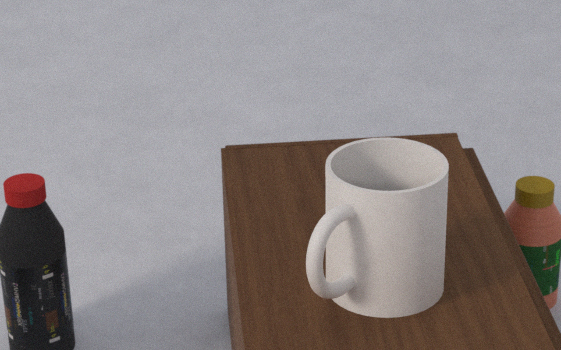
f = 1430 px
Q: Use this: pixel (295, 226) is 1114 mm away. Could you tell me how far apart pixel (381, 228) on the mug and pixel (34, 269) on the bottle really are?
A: approximately 364 mm
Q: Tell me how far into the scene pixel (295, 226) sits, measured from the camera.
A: 1114 mm
